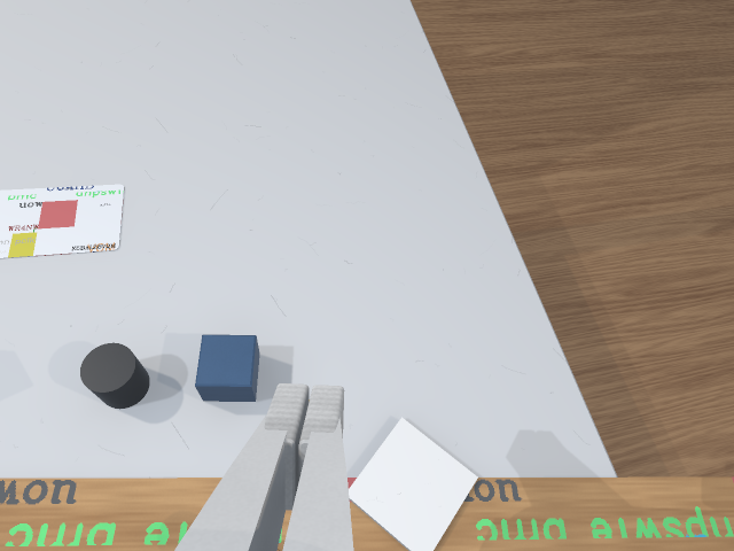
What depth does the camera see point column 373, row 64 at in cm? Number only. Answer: 45.1
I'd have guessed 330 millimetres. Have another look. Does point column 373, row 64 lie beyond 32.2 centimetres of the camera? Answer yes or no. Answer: Yes
